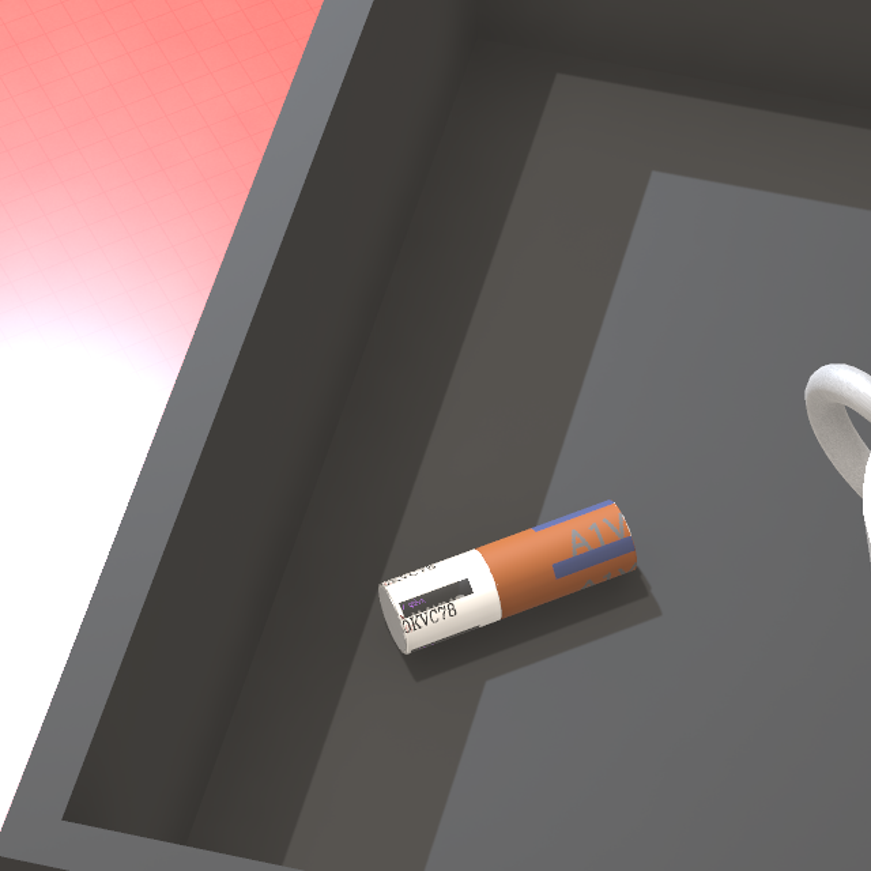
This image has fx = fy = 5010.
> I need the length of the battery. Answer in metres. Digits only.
0.07
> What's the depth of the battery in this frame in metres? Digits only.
1.39
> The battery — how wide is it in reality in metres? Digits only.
0.02
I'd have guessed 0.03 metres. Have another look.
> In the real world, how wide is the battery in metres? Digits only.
0.02
